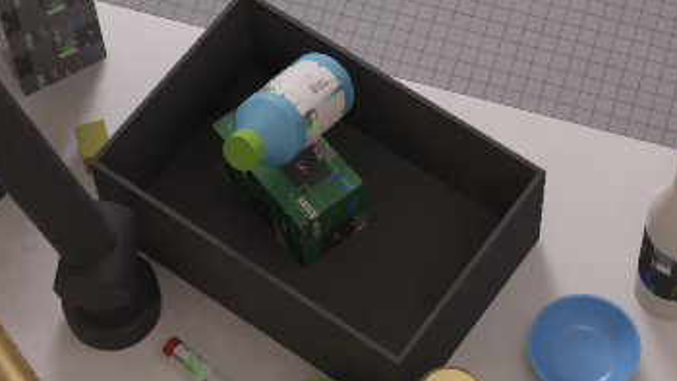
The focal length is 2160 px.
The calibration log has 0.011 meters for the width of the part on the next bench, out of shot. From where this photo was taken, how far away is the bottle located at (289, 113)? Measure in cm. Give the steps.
True span: about 5.6 cm
Endpoints: (263, 88), (309, 143)
Span in the image = sqrt((309 - 263)^2 + (143 - 88)^2) = 72 px
Depth = focal length * true span / span in the image = 2160 * 5.6 / 72 = 168.0 cm
